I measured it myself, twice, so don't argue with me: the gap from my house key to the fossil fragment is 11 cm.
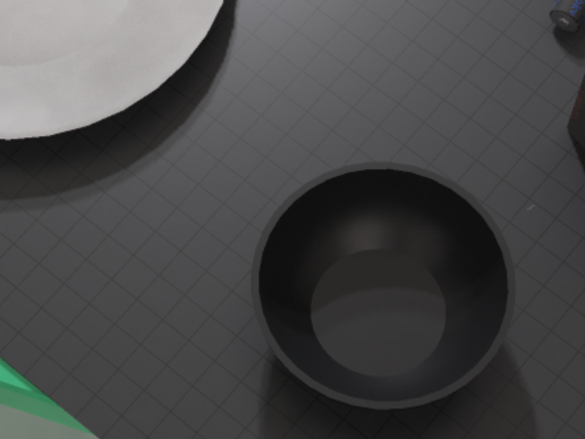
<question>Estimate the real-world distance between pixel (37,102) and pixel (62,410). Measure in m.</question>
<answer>0.129 metres</answer>
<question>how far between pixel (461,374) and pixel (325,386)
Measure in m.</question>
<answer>0.055 metres</answer>
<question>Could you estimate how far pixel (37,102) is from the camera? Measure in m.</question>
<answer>0.845 metres</answer>
